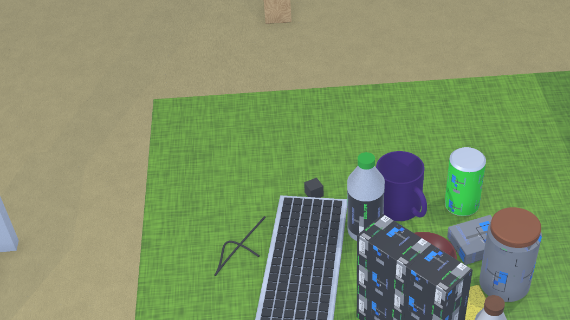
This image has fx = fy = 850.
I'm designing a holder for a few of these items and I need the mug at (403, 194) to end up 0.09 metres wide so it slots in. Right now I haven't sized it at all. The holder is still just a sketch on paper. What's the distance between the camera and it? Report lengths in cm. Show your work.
Actual span ≈ 7.1 cm
Endpoints: (385, 188), (423, 182)
Apparent span = √((423 - 385)² + (188 - 182)²) = 38 px
Distance from the camera = focal length · actual span / apparent span = 850 · 7.1 / 38 = 158.8 cm
